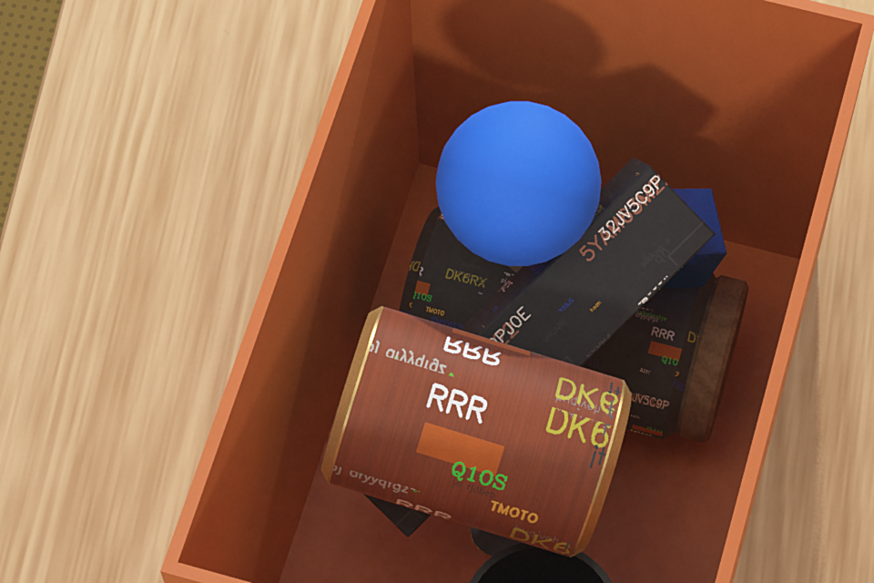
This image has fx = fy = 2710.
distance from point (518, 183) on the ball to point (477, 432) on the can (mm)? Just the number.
99

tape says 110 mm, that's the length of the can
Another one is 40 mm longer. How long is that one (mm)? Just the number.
150

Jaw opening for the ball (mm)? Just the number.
66

